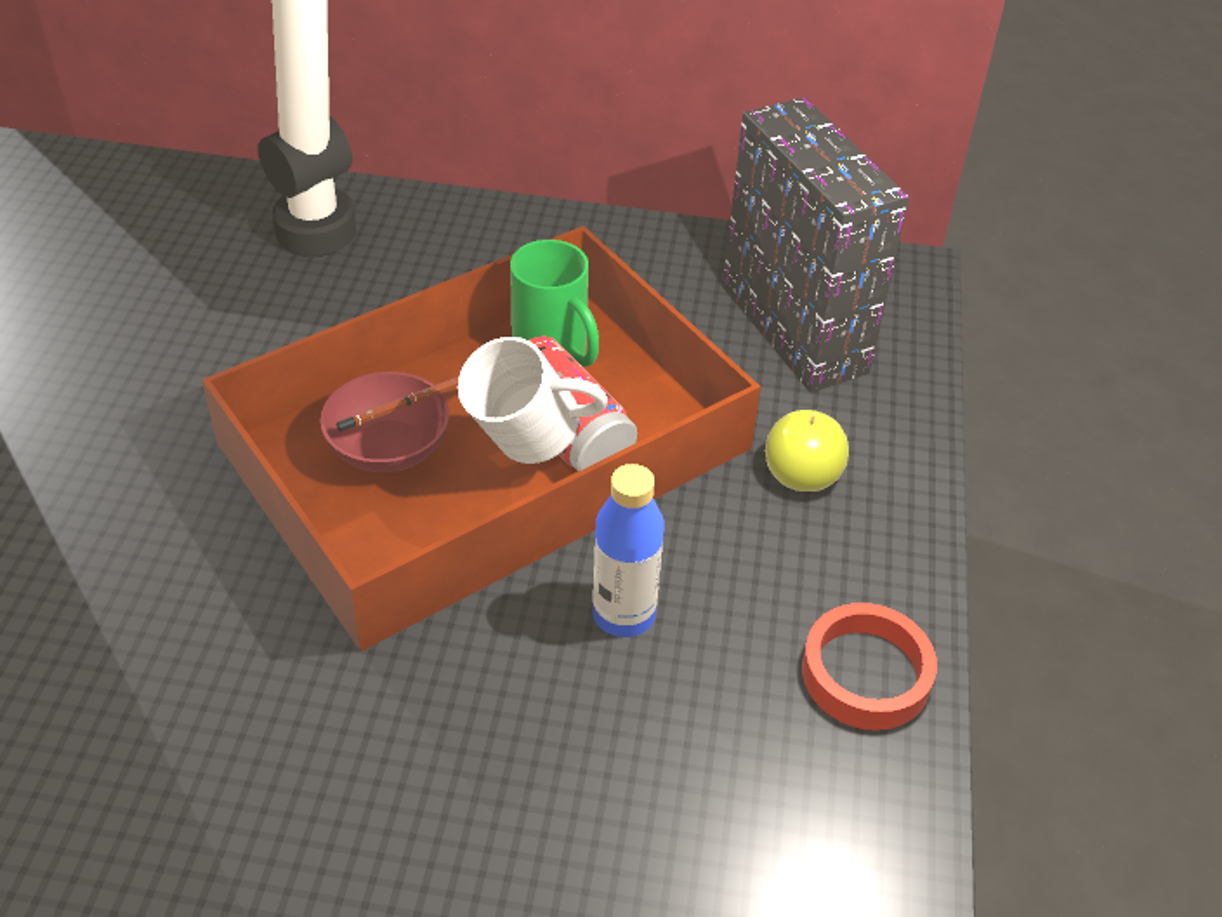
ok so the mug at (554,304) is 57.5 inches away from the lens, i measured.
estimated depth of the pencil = 55.8 inches
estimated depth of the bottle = 47.5 inches
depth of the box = 56.4 inches
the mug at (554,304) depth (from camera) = 57.5 inches
